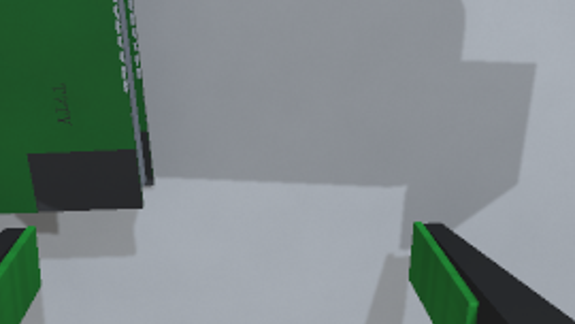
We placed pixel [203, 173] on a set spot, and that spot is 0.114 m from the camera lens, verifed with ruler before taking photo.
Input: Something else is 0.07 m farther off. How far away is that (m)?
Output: 0.184 m.
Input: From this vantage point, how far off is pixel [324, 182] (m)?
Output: ~0.115 m.
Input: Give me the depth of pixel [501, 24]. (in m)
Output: ~0.104 m.
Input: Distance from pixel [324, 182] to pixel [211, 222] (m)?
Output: ~0.025 m.
